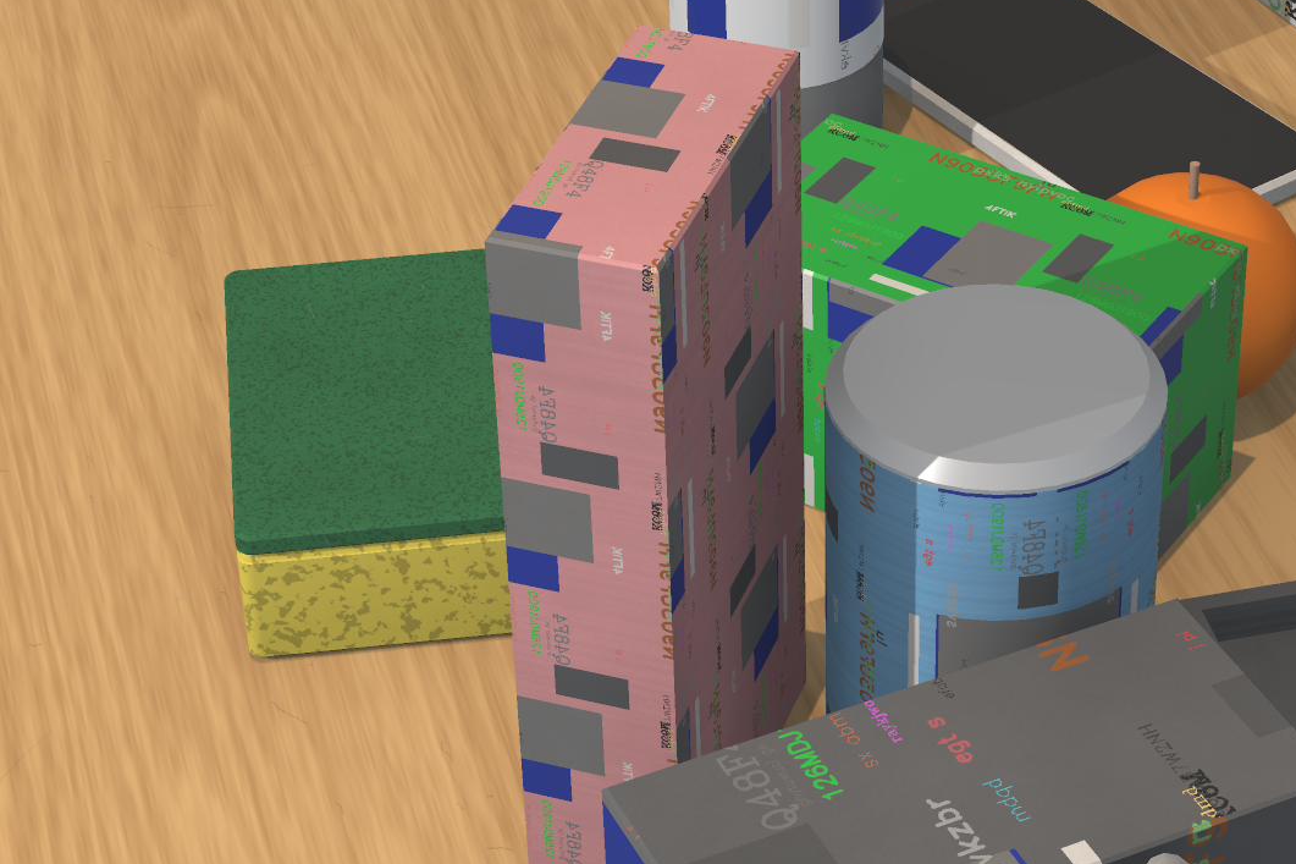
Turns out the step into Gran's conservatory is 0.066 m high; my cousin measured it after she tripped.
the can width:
0.073 m
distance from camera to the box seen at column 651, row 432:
0.749 m
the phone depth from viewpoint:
1.092 m
